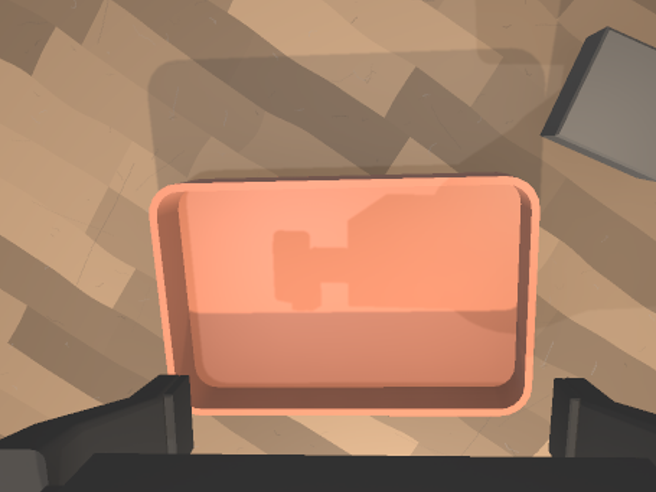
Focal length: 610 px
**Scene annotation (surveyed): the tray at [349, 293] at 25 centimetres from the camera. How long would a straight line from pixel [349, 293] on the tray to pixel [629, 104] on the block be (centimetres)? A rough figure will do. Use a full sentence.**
As the crow flies, pixel [349, 293] on the tray to pixel [629, 104] on the block is 12 centimetres.

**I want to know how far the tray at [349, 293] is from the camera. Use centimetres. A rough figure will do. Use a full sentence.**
Along the camera's viewing axis, the tray at [349, 293] is 25 centimetres out.

